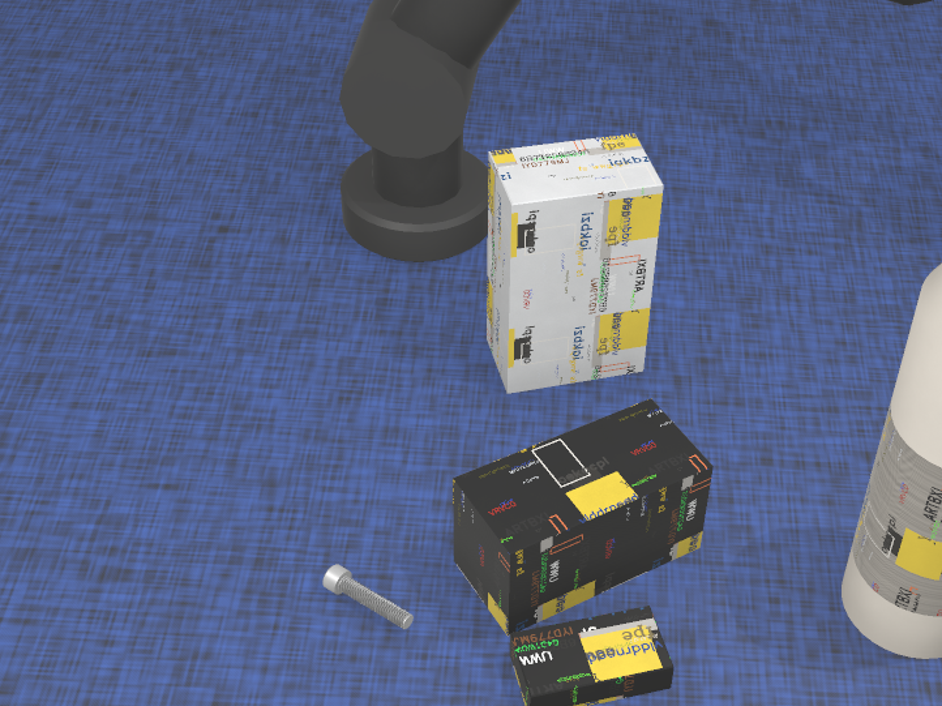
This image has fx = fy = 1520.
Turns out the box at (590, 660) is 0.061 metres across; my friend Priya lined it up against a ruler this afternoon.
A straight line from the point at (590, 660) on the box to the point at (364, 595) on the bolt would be 0.175 metres long.
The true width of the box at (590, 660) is 0.061 metres.
